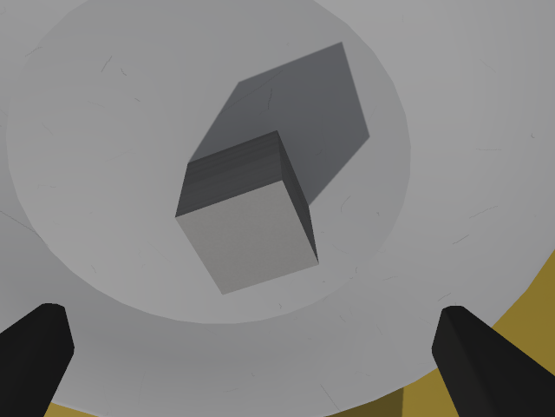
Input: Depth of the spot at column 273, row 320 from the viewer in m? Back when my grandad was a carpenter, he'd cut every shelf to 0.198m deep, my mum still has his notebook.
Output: 0.225
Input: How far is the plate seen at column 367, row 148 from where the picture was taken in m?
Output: 0.177
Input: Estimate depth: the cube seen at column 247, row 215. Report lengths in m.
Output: 0.148
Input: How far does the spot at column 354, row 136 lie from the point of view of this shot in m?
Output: 0.174
